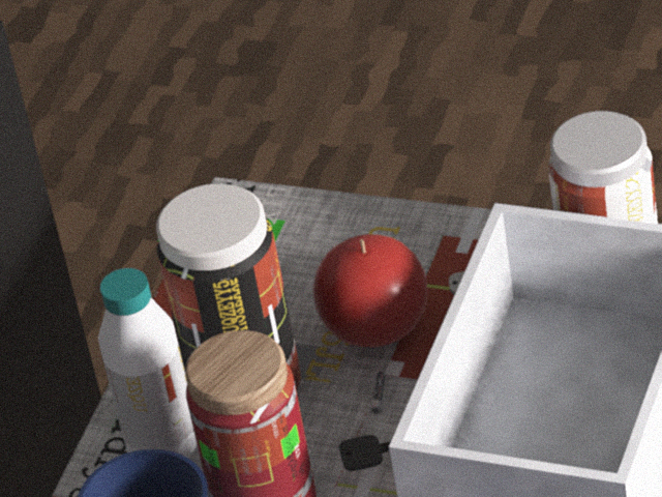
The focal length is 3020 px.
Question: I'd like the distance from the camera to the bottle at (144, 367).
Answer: About 1.91 metres.

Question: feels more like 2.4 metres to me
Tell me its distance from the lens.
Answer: About 1.91 metres.

